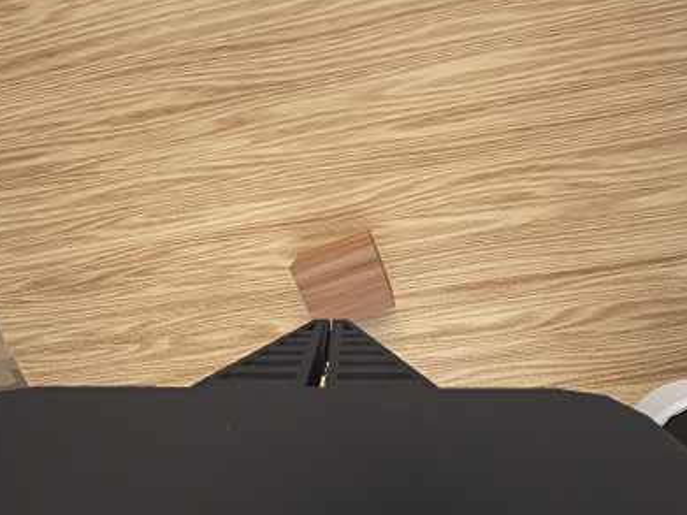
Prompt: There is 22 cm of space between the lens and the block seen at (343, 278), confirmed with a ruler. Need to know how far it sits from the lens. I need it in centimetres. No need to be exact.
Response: 22 cm

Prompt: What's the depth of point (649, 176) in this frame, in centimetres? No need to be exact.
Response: 22 cm

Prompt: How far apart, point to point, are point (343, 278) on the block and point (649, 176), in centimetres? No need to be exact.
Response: 21 cm

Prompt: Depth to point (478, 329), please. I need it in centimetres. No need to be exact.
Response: 26 cm

